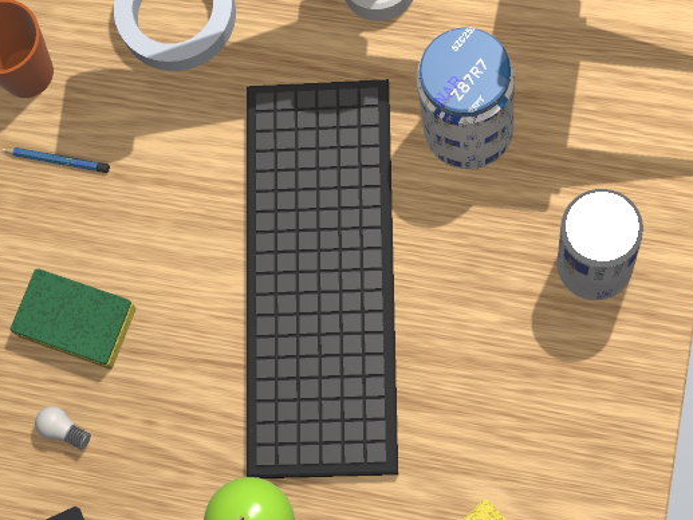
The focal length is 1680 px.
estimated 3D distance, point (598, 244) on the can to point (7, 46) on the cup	2 ft
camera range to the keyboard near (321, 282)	5 ft
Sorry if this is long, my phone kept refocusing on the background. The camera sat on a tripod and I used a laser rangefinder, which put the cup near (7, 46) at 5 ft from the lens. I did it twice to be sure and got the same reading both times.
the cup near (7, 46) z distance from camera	5 ft
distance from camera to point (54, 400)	5 ft
